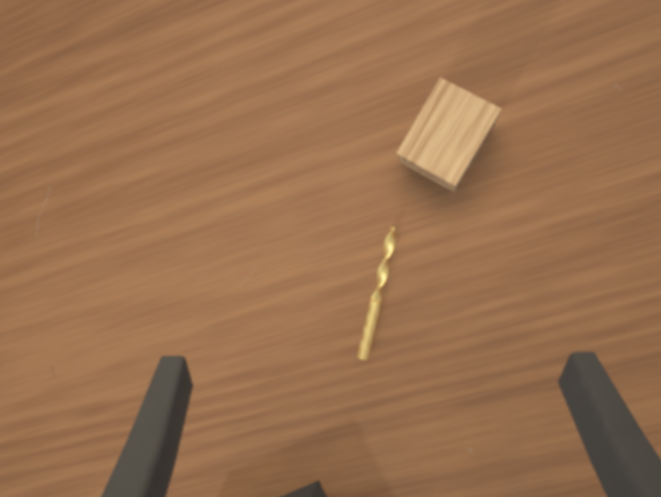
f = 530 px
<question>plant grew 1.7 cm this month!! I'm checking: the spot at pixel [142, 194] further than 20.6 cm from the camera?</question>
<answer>yes</answer>
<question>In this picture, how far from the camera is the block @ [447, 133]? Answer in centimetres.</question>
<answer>It's about 19.3 cm away.</answer>
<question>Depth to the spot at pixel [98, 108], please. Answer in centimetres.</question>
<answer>Roughly 25.3 cm.</answer>
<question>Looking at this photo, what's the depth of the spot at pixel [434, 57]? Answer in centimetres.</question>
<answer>Close to 22 cm.</answer>
